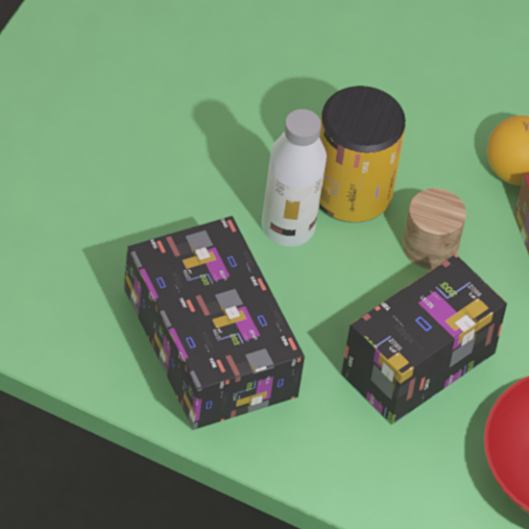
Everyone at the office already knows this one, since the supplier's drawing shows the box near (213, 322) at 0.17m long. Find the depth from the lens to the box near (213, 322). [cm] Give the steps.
True size ≈ 17.0 cm, as given
Opposite edges: (171, 233), (257, 409)
Apparent size = √((257 - 171)² + (409 - 233)²) = 196 px
Focal length ≈ 3560 px
Distance from the camera = focal length × true size / apparent size = 3560 × 17.0 / 196 = 308.8 cm
